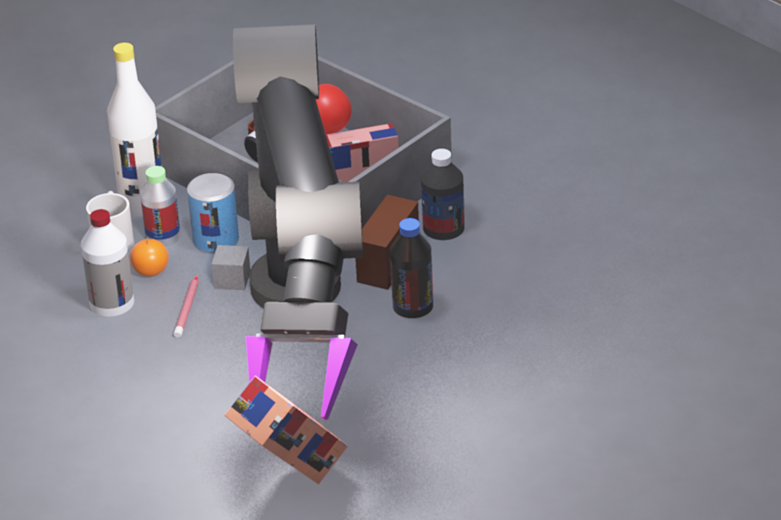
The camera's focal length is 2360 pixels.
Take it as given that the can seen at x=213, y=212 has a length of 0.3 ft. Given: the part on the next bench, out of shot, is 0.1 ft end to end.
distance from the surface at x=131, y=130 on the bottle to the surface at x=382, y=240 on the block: 1.1 ft
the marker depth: 9.2 ft
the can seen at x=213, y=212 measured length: 0.3 ft
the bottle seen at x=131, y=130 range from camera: 9.5 ft
